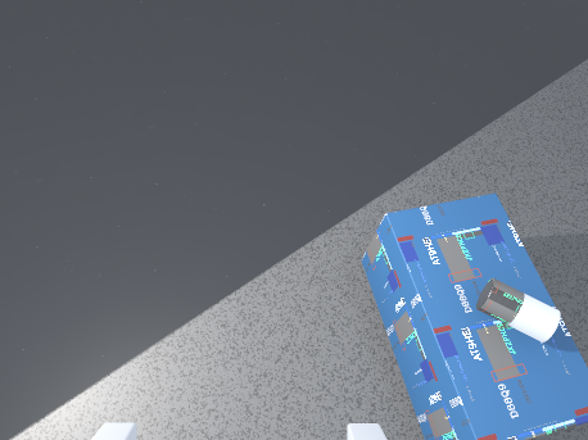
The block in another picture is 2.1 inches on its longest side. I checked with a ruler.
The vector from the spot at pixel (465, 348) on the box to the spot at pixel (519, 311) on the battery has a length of 1.8 inches.
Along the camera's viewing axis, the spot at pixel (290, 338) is 17.9 inches out.
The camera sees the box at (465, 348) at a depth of 14.6 inches.
